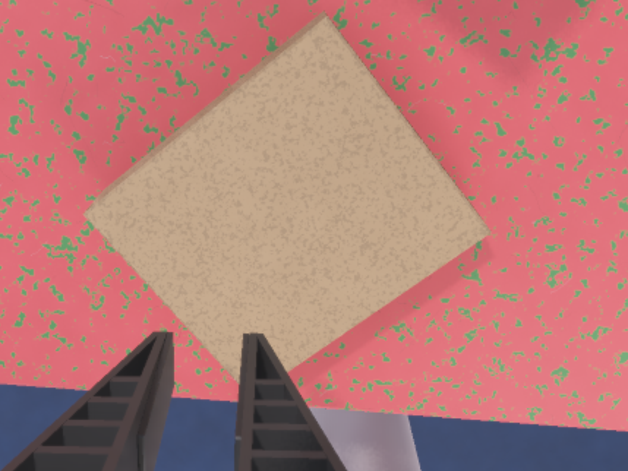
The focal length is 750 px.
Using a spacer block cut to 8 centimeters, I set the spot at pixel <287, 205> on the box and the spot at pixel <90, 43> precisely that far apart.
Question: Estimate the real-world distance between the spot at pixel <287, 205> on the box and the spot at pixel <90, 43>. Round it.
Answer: 8 centimeters.

